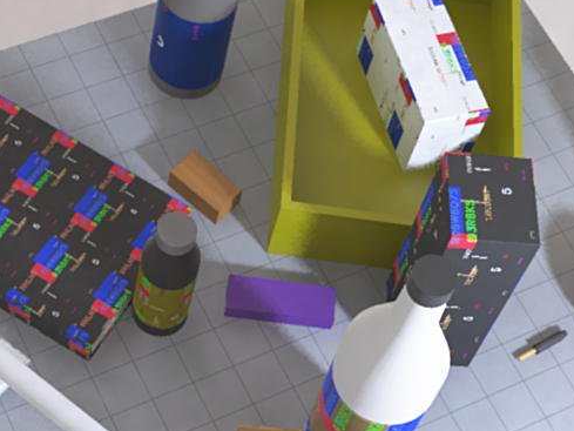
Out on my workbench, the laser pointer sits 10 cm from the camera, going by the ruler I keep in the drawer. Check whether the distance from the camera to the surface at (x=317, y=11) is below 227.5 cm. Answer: yes
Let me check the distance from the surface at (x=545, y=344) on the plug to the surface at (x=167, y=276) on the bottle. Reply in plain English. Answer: The straight-line distance between the surface at (x=545, y=344) on the plug and the surface at (x=167, y=276) on the bottle is 33.5 cm.
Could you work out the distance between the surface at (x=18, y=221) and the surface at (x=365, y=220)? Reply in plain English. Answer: Going straight from the surface at (x=18, y=221) to the surface at (x=365, y=220) covers 27.8 cm.
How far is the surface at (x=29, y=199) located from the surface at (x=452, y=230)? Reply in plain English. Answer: Going straight from the surface at (x=29, y=199) to the surface at (x=452, y=230) covers 36.5 cm.
